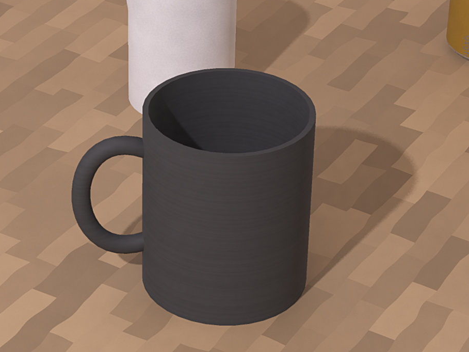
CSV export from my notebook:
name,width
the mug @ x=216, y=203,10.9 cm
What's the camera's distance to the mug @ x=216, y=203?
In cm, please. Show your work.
True size = 10.9 cm (as stated)
Opposite edges: (72, 187), (310, 201)
Size in the image = sqrt((310 - 72)**2 + (201 - 187)**2) = 238 px
Focal length ~ 1820 px
Distance = focal length * true size / size in the image = 1820 * 10.9 / 238 = 83.4 cm
